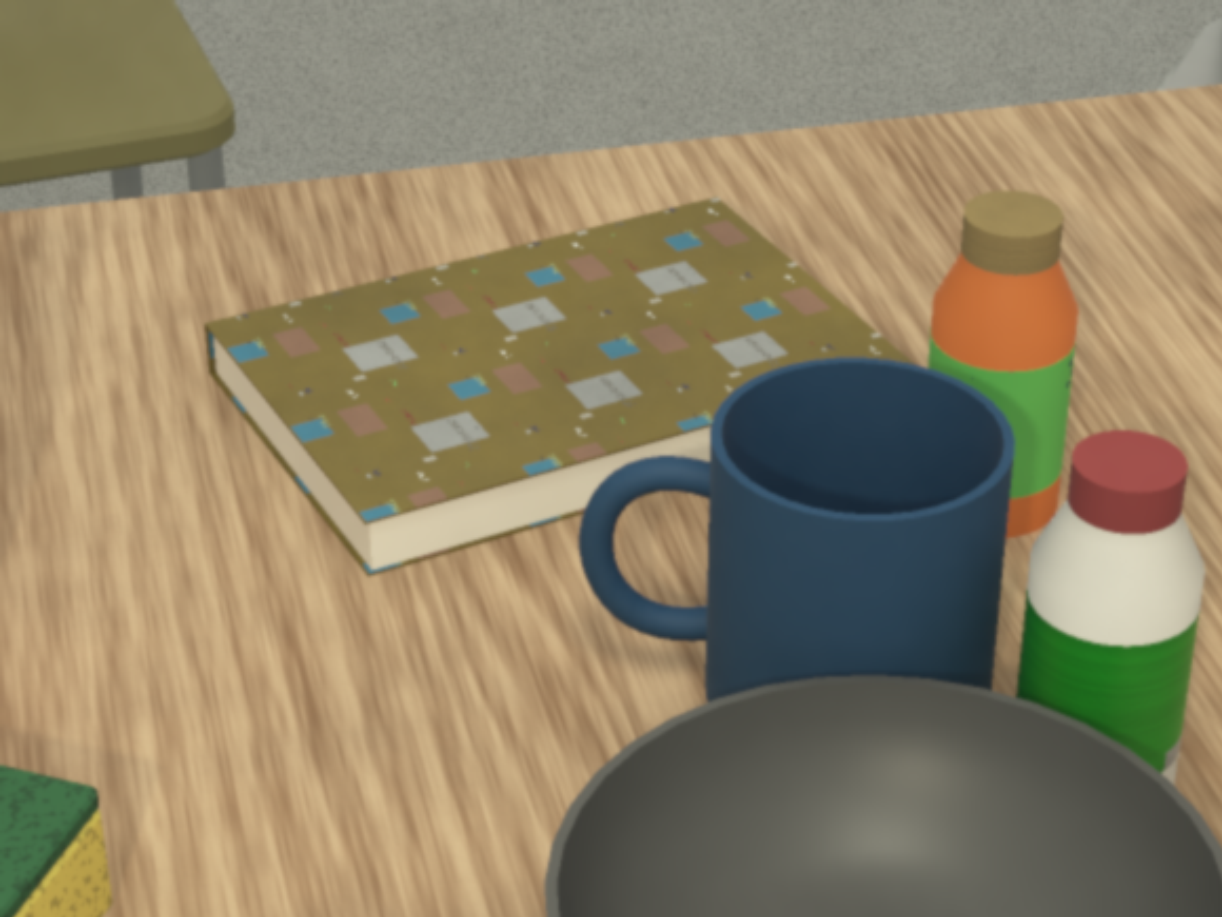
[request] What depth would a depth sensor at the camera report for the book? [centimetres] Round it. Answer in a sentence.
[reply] The depth at the book is 92 centimeters.
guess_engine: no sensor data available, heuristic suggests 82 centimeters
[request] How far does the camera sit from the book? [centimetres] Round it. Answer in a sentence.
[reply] Along the camera's viewing axis, the book is 92 centimeters out.
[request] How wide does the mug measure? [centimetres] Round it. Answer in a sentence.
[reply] Measured across, the mug comes to 12 centimeters.
